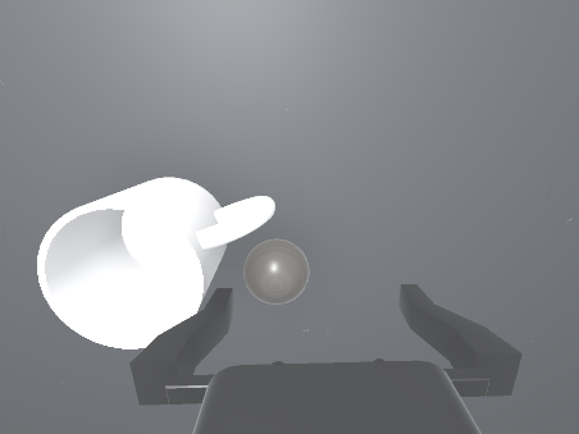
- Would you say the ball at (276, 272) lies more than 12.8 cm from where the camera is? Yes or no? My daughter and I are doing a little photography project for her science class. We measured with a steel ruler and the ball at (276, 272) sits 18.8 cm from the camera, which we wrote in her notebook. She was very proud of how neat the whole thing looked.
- yes
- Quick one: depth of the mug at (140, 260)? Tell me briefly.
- It's 22.1 cm away.
